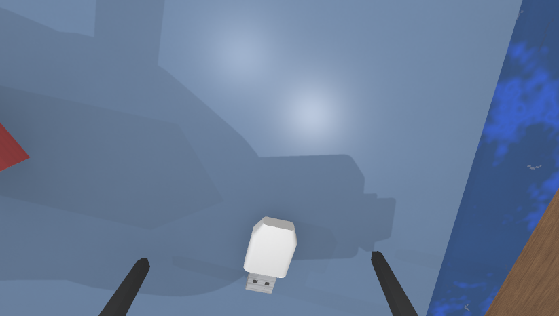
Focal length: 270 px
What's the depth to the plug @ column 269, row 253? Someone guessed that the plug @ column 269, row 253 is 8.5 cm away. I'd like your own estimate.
Around 11.1 cm.
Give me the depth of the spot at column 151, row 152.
Around 10.3 cm.
